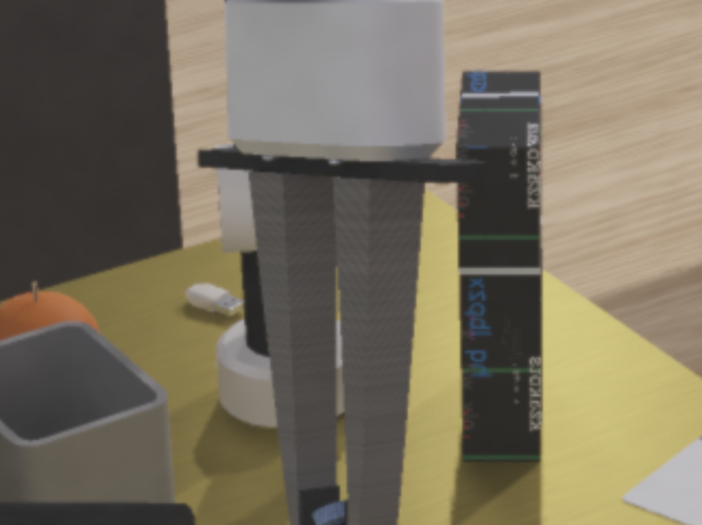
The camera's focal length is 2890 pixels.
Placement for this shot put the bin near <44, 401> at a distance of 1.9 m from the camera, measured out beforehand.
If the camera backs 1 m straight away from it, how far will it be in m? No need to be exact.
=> That would be 2.9 m.
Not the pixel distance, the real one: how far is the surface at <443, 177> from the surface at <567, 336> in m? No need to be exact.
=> Straight line: 0.9 m.
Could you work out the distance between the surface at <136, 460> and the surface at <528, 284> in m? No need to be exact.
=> 0.27 m
